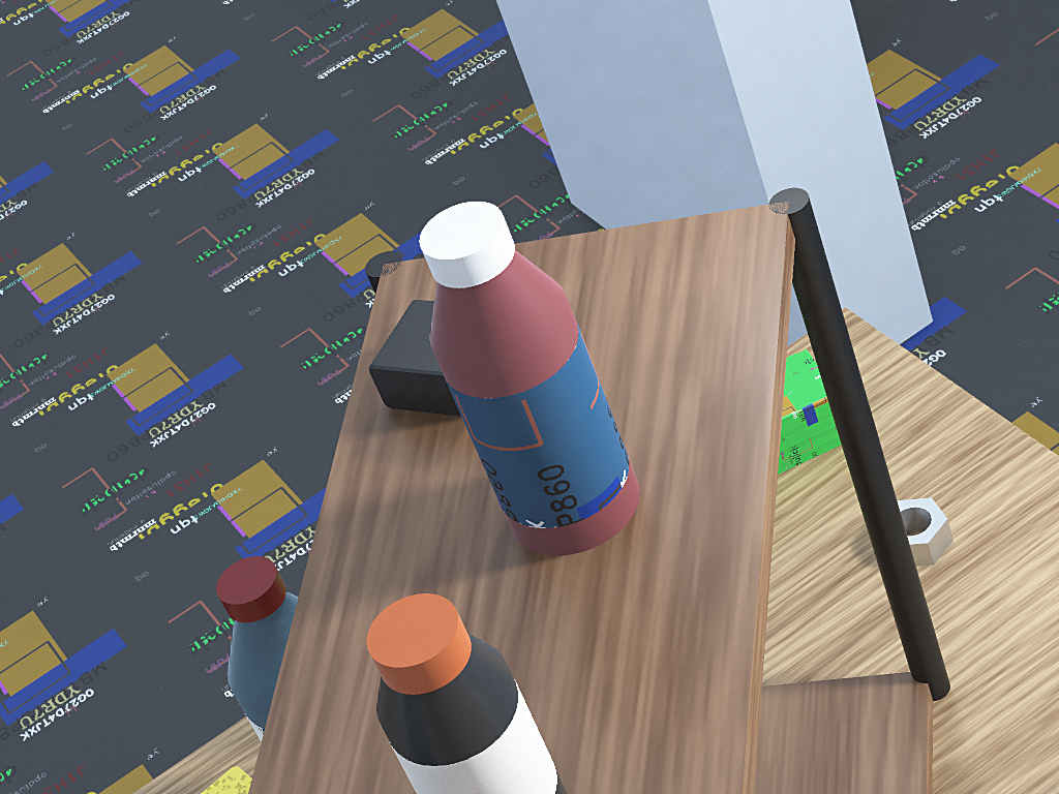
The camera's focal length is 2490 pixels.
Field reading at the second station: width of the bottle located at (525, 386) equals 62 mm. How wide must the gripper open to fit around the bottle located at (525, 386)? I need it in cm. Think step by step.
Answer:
True size = 6.2 cm (as stated)
There's nothing to calculate: the width is 6.2 cm.
